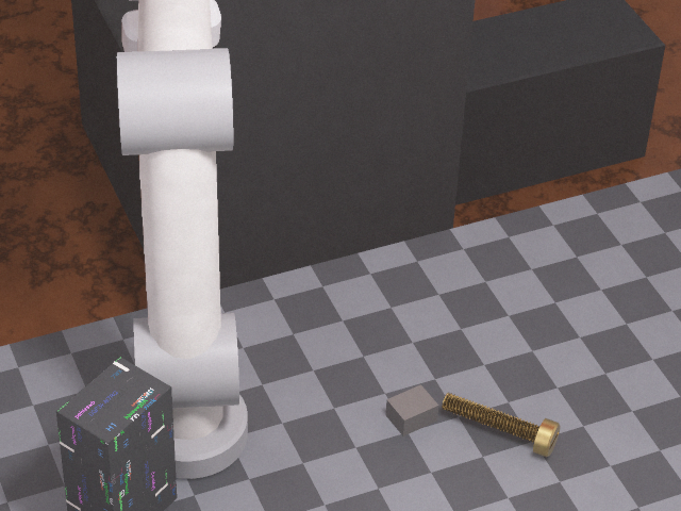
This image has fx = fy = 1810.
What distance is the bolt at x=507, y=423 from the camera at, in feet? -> 6.2 ft
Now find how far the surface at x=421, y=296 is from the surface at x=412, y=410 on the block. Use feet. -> 0.7 ft
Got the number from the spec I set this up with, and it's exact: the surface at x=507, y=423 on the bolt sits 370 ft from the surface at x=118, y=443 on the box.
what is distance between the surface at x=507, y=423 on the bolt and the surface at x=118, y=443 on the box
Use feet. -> 370 ft can't be right. It looks like about 1.4 ft.
